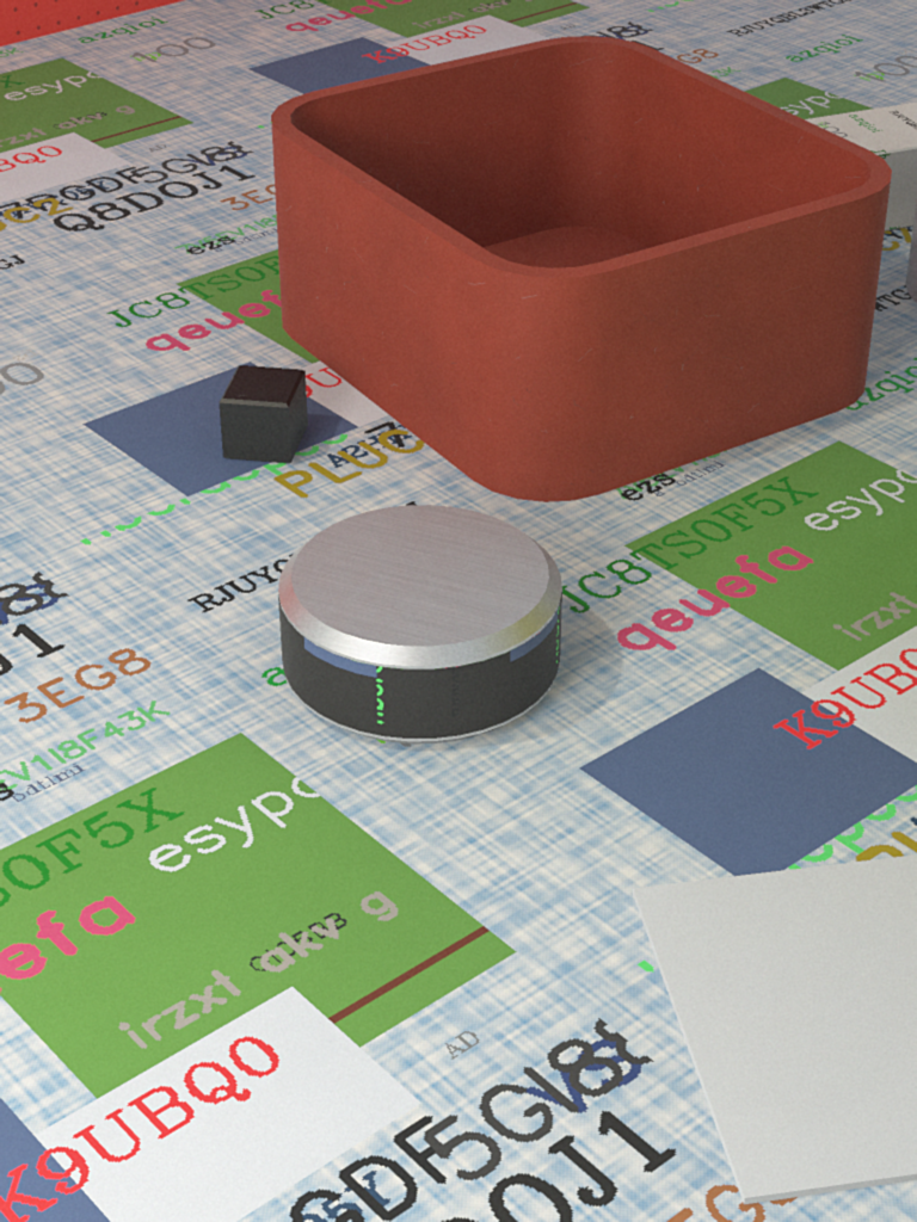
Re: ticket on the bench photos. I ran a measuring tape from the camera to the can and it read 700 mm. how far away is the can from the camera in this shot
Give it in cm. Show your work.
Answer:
Depth = 70.0 cm (your figure)
So the depth is 70.0 cm.
